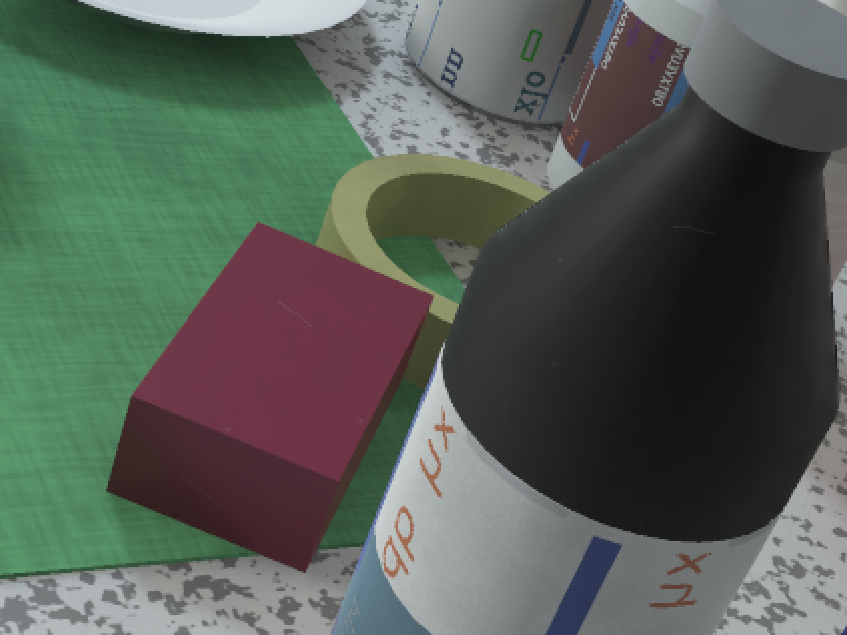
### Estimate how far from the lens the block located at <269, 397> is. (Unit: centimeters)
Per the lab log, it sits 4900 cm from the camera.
Roughly 43.6 cm. The 4900 cm figure must have the wrong number or unit.

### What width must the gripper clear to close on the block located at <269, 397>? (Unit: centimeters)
5.5 cm

